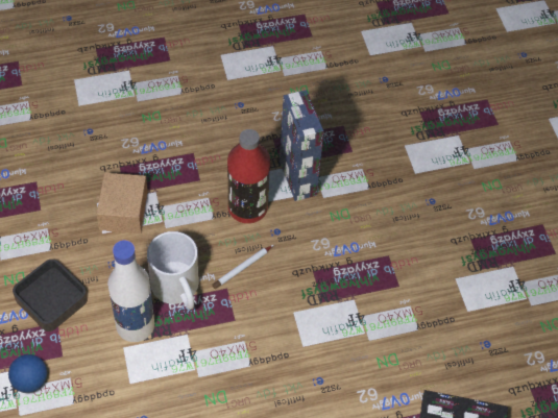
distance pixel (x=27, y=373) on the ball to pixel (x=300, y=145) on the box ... 53 cm
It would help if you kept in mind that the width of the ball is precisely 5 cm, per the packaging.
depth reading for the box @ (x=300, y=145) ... 164 cm
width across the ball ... 5 cm
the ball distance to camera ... 153 cm
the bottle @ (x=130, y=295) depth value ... 151 cm
